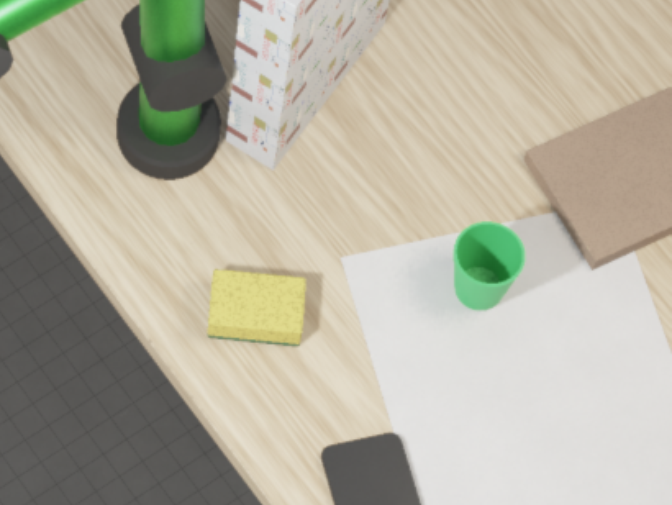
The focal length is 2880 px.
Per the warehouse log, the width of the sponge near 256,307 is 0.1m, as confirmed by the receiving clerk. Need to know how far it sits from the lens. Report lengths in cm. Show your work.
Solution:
Physical size ≈ 10.0 cm (as stated)
Edge pixels: (209, 303), (302, 312)
Size in the image = √((302 − 209)² + (312 − 303)²) = 93 px
Distance = focal length × physical size / size in the image = 2880 × 10.0 / 93 = 309.7 cm
